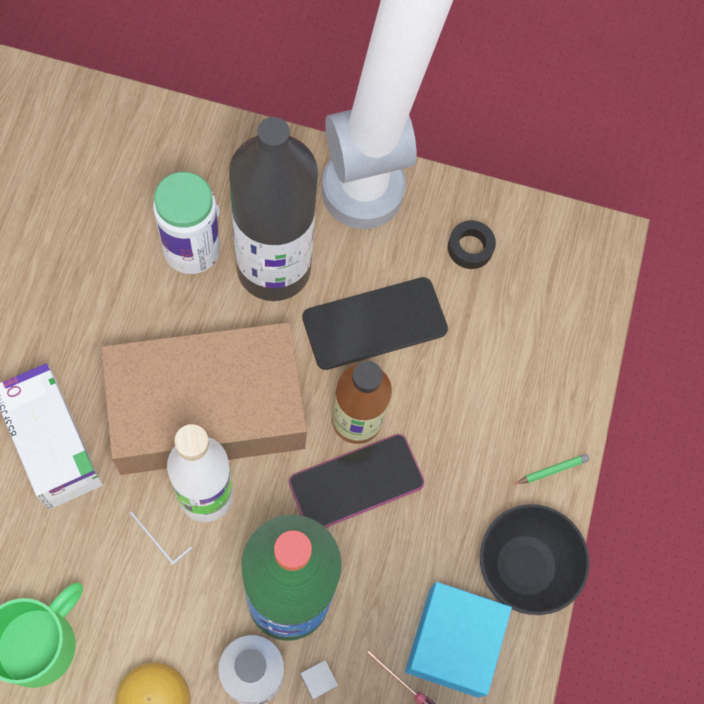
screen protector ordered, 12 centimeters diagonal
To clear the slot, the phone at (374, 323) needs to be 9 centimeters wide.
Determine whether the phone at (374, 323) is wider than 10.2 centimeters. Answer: no
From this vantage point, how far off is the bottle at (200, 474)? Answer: ~108.7 centimeters
